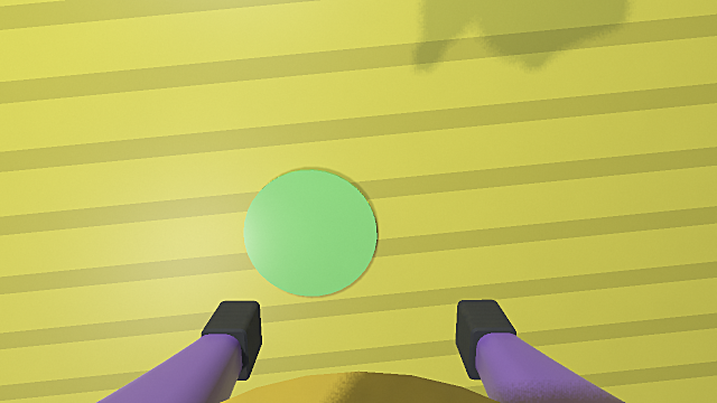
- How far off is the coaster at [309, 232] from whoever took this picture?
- 27.8cm
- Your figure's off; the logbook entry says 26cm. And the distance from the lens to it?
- 26cm
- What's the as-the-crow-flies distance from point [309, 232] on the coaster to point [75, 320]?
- 16cm
